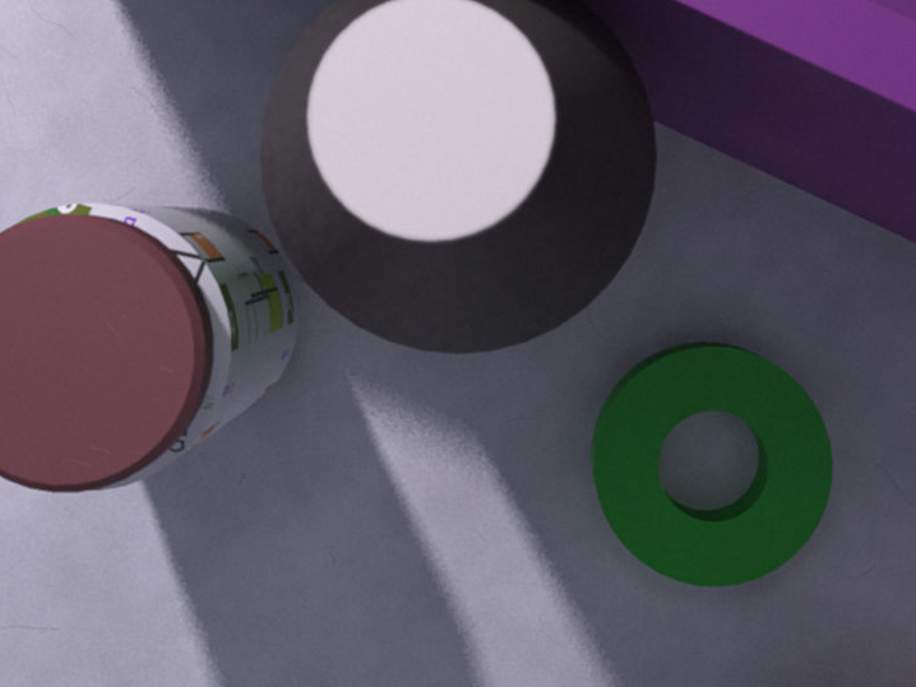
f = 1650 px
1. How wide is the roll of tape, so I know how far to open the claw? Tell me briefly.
Something like 68 millimetres.
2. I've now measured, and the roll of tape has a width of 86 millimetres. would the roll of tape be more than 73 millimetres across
yes
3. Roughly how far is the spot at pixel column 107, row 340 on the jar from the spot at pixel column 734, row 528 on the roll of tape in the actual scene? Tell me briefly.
Straight line: 263 millimetres.
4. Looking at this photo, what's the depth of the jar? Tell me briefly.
Depth: 443 millimetres.
